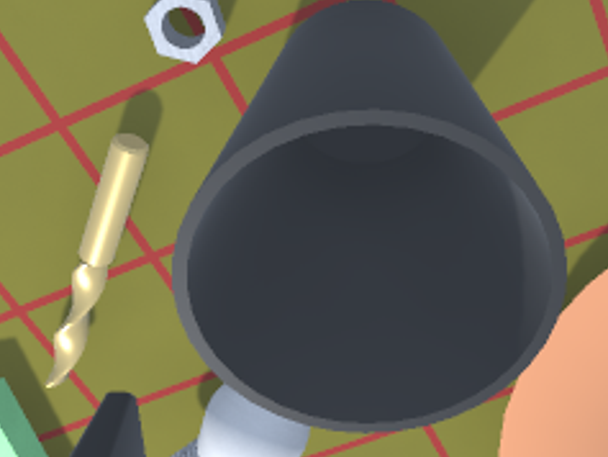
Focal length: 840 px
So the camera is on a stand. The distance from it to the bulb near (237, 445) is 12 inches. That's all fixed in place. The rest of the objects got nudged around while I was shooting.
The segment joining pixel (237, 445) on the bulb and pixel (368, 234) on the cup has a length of 4 inches.
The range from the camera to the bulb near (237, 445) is 12 inches.
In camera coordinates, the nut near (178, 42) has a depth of 10 inches.
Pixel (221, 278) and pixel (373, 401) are 2 inches apart.
